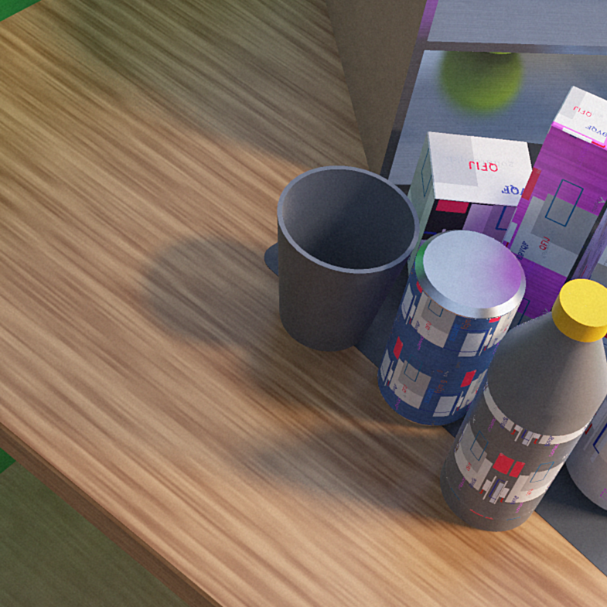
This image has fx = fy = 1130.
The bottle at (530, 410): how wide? about 61 mm
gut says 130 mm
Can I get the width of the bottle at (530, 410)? about 61 mm
